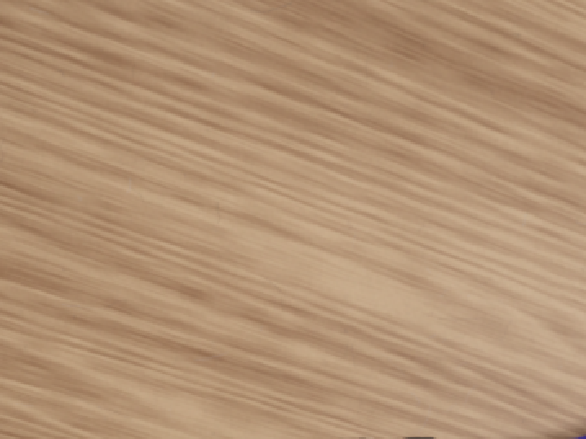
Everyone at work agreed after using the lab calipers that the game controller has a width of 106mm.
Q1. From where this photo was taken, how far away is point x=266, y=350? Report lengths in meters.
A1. around 0.225 meters

